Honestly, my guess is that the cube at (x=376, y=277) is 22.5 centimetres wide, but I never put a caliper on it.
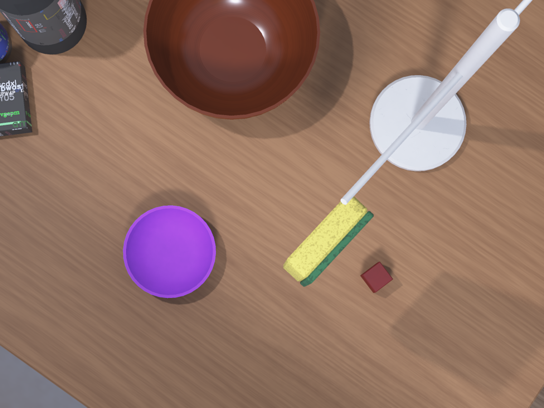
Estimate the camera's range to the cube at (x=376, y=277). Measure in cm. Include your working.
Real size ≈ 2.5 cm
Edges: (367, 284), (386, 270)
Apparent size = √((386 - 367)² + (284 - 270)²) = 24 px
Focal length ≈ 1050 px
Depth = focal length · real size / apparent size = 1050 · 2.5 / 24 = 109.4 cm
